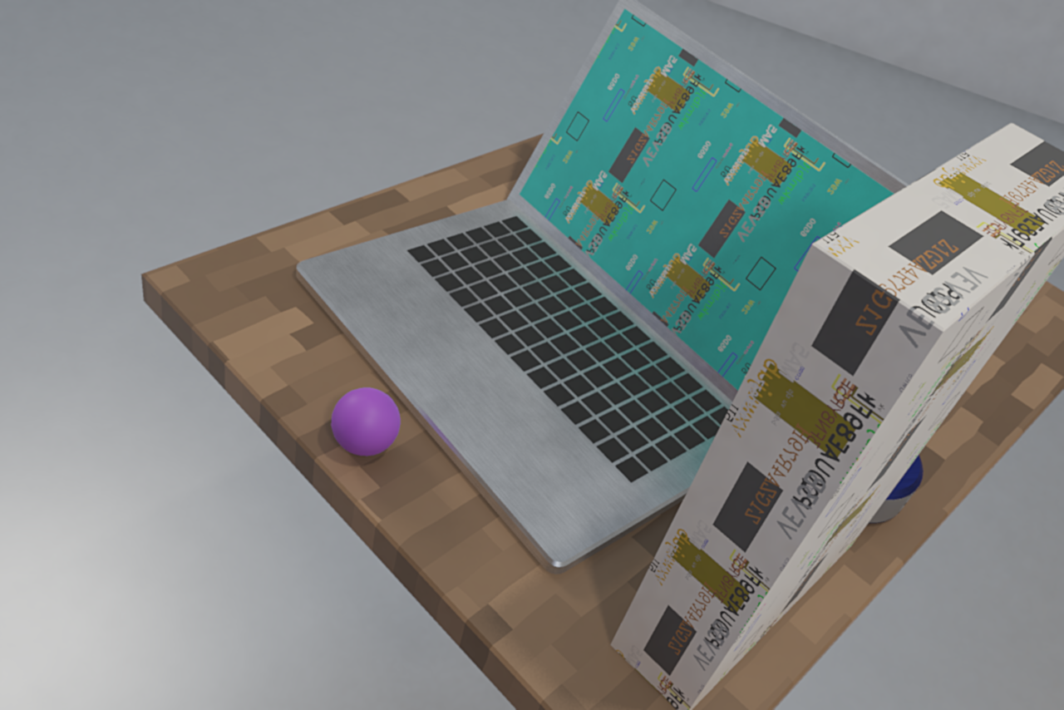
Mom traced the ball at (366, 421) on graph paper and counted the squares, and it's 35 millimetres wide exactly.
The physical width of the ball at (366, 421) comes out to 35 millimetres.
